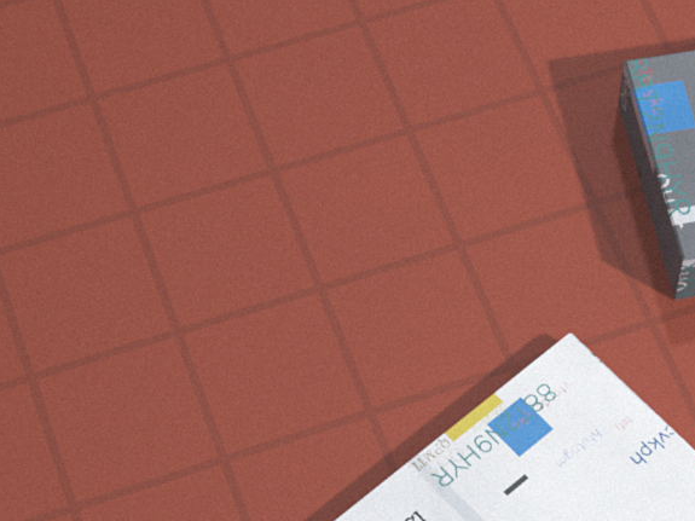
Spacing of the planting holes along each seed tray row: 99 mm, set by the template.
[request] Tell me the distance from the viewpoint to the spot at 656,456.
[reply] It's 799 mm away.
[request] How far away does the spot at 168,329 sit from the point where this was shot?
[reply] 837 mm.
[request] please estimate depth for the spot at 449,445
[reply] The depth is 802 mm.
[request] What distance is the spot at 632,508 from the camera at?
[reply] I'd say 789 mm.
